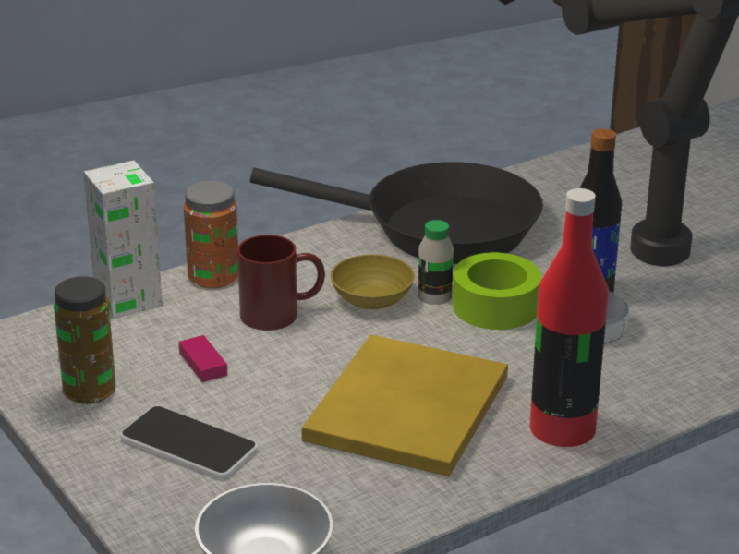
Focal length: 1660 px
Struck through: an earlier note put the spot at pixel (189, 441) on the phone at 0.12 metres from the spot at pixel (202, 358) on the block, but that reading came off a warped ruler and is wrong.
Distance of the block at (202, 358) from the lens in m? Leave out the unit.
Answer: 1.99
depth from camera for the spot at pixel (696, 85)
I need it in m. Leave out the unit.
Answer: 2.08
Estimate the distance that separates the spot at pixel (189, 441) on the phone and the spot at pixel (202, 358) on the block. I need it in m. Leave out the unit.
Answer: 0.16
